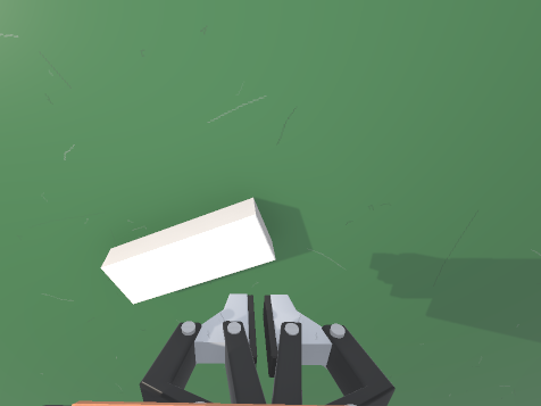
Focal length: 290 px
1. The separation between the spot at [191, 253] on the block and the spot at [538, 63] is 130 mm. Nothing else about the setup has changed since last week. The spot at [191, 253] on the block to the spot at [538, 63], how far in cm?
13
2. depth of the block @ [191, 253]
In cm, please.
11
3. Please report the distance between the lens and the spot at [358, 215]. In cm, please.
12.7
